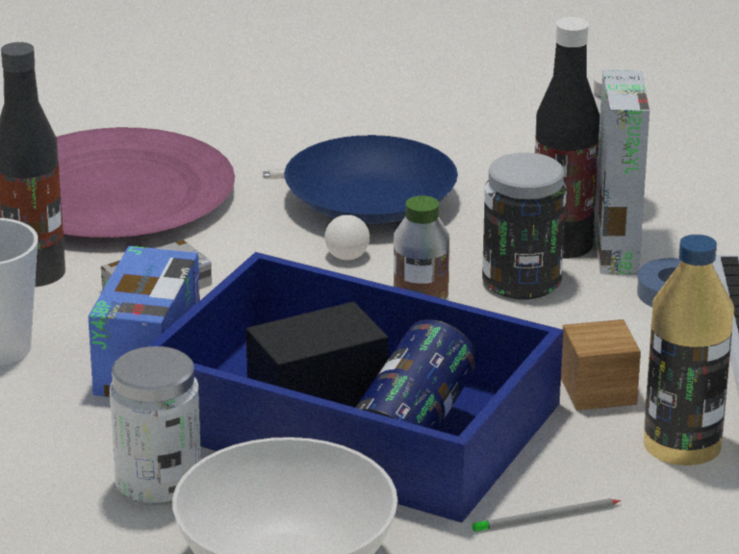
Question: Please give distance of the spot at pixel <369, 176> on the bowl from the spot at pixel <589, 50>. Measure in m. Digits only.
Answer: 0.41

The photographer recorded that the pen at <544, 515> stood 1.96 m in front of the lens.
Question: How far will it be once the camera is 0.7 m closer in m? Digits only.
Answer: 1.26

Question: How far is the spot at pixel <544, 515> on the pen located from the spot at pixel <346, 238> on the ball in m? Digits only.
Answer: 0.45

